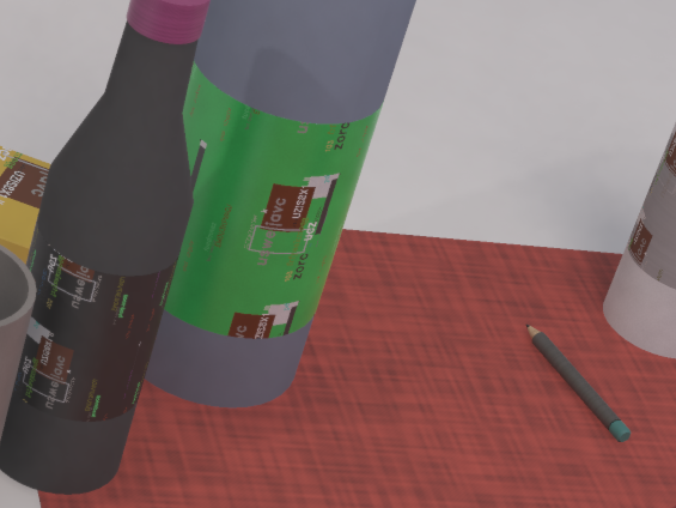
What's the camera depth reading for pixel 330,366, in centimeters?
112 centimetres
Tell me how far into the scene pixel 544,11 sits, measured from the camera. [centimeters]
151.9 centimetres
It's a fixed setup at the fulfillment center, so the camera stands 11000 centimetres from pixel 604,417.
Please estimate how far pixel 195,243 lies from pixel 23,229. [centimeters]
11.2 centimetres
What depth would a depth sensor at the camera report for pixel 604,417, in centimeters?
Roughly 113.7 centimetres. The 11000 centimetres figure must have the wrong number or unit.
